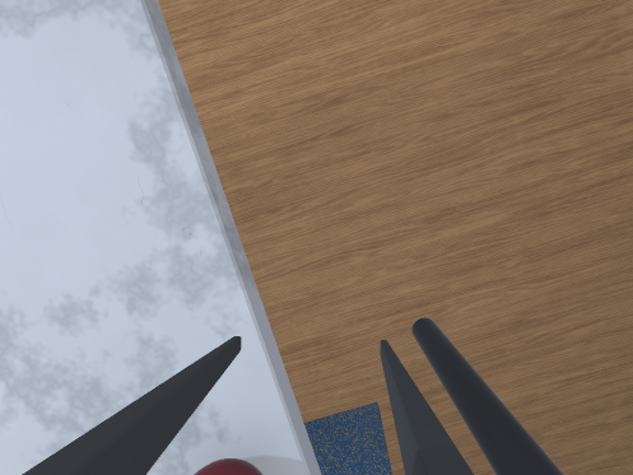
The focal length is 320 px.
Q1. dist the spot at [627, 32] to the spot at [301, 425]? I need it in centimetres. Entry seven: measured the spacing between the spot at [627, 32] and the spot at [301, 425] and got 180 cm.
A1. 180

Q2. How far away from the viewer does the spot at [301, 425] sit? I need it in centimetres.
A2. 31.1

